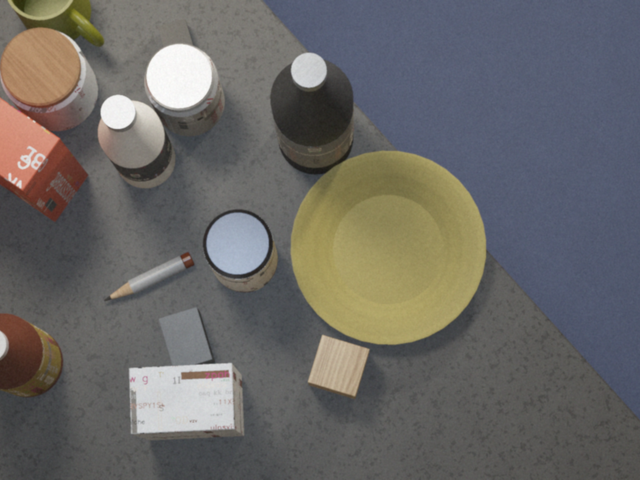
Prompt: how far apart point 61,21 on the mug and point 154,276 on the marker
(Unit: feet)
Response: 0.9ft.

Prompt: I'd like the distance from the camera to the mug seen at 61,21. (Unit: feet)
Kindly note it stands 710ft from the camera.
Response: Roughly 6.2ft. The 710ft figure must have the wrong number or unit.

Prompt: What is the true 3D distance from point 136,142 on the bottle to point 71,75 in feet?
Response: 0.4ft.

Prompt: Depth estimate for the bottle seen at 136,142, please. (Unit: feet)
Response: 5.9ft.

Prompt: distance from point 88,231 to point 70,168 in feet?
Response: 0.3ft.

